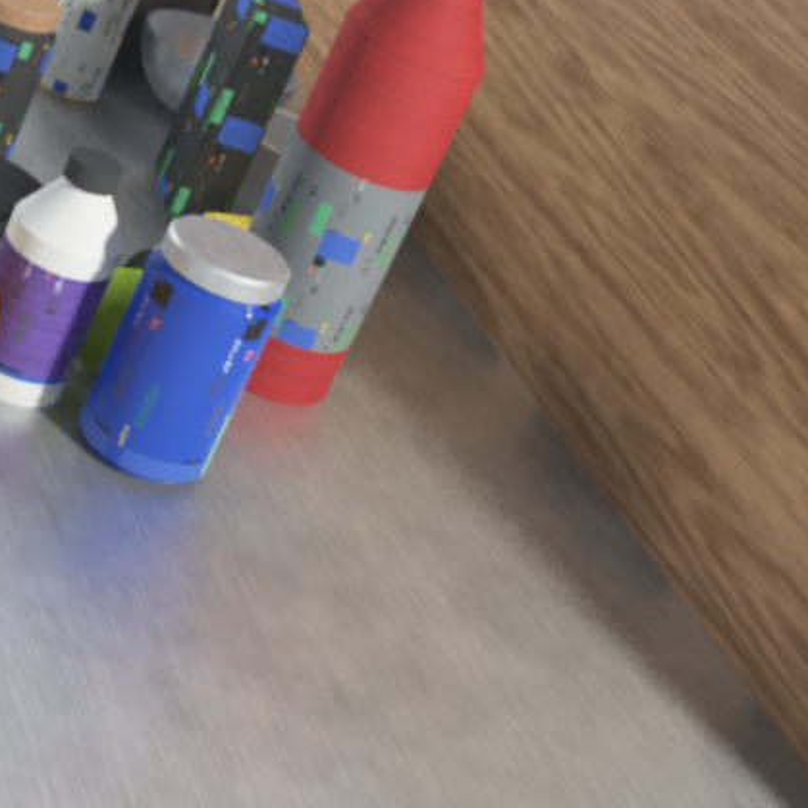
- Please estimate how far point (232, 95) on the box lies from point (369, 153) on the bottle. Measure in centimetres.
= 23.1
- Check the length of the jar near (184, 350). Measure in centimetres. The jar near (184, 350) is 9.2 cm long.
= 9.2
